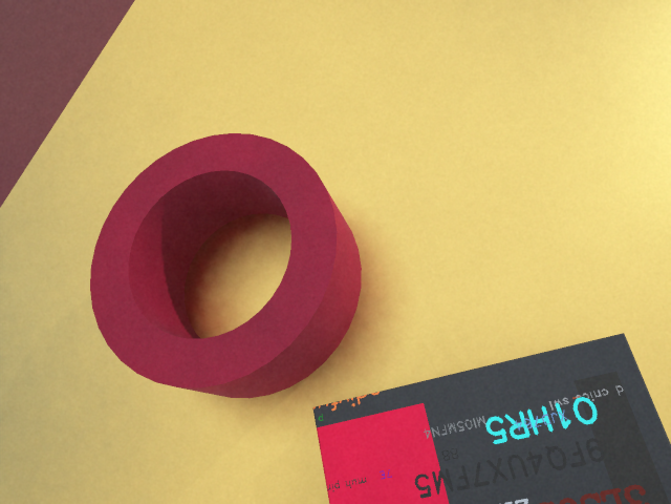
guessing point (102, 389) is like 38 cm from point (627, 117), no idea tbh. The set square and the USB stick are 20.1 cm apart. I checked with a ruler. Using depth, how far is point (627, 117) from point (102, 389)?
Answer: 29 cm
